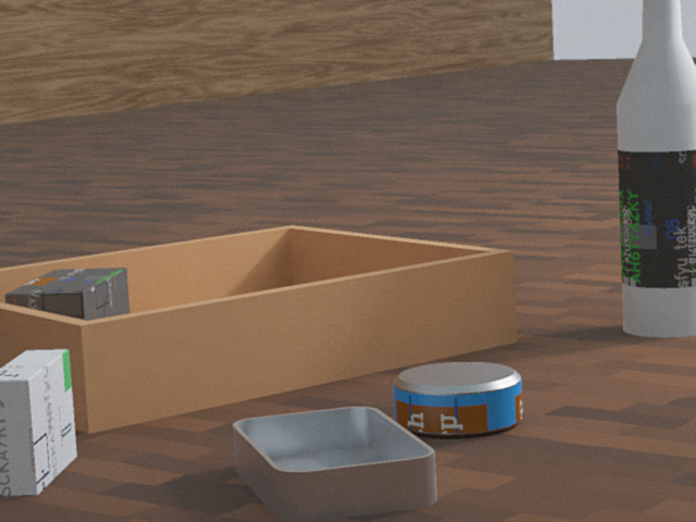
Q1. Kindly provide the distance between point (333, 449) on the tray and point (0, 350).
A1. 308 mm

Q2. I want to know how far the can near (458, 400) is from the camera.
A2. 1205 mm

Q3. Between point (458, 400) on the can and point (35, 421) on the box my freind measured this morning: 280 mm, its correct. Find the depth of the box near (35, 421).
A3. 1169 mm

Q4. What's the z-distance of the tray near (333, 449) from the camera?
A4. 1234 mm

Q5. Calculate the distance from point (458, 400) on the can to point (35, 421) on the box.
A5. 280 mm

